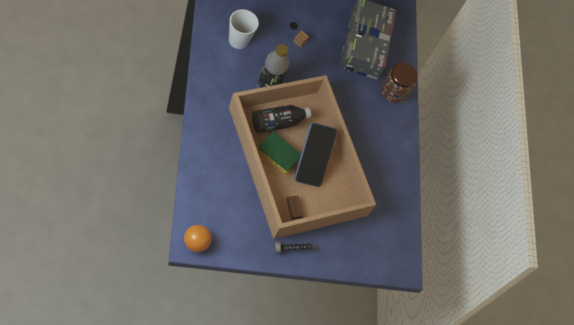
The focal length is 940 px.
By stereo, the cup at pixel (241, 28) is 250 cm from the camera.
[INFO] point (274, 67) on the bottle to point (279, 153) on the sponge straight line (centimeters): 22
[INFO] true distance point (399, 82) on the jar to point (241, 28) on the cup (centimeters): 44
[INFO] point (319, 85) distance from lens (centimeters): 245
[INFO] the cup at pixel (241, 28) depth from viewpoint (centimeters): 250
